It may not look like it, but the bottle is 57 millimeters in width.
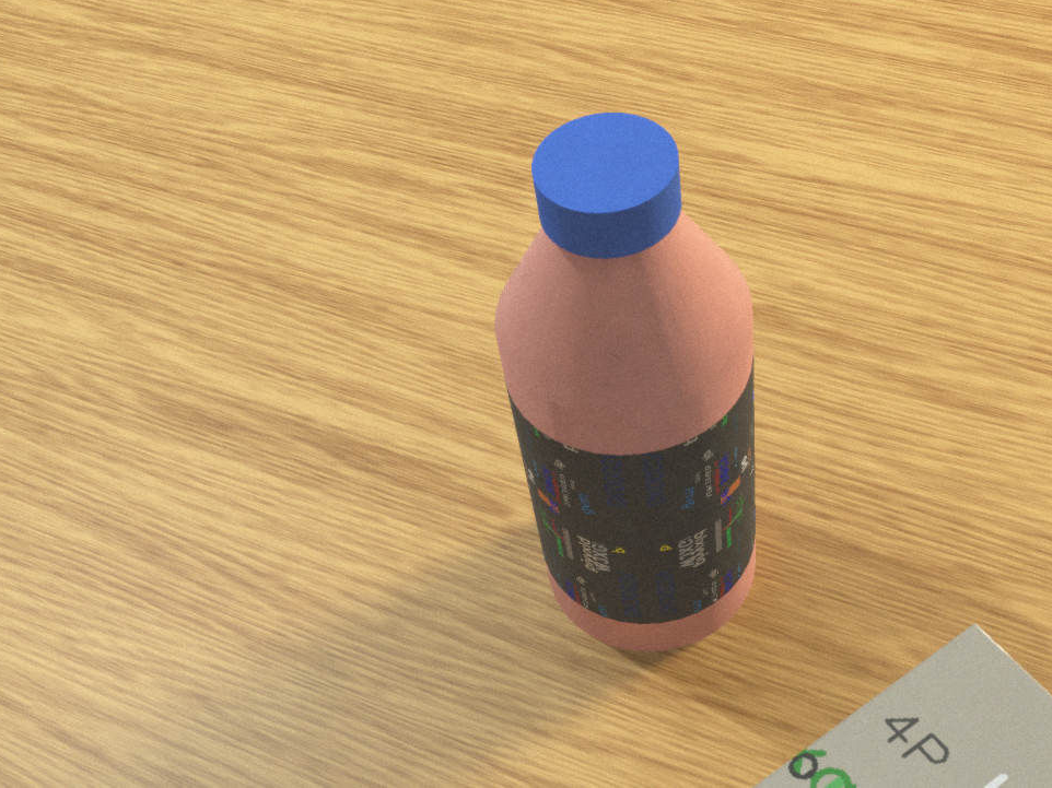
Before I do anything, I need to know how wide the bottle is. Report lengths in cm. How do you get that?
True size = 5.7 cm (given)
There's nothing to calculate: the width is 5.7 cm.
